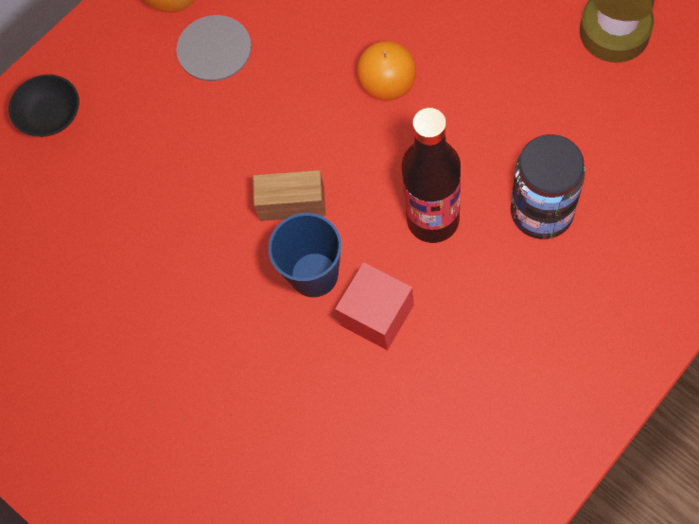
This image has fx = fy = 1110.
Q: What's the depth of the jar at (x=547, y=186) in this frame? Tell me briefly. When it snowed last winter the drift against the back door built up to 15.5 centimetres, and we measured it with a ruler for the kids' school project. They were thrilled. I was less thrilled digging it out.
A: 111.2 centimetres or so.
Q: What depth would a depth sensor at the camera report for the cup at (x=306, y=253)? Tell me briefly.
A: Close to 123.7 centimetres.
